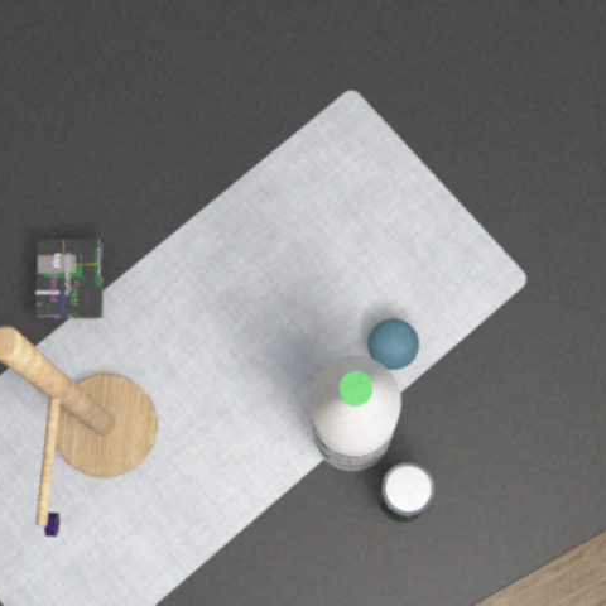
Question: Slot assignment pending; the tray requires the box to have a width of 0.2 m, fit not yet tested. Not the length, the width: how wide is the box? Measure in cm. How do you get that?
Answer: Depth ~ 158.6 cm
Endpoints: (37, 279), (102, 279)
Size in pixels = 102 - 37 = 65 px
Focal length ~ 1410 px
Real size = depth * size in pixels / focal length = 158.6 * 65 / 1410 = 7.3 cm
